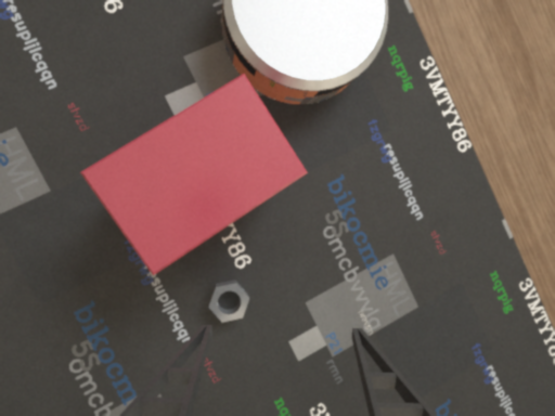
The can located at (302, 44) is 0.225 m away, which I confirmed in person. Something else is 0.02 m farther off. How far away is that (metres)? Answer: 0.245 m
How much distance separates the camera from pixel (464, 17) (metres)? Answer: 1.514 m
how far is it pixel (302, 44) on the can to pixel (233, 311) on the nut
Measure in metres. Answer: 0.169 m
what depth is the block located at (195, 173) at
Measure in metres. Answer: 0.173 m
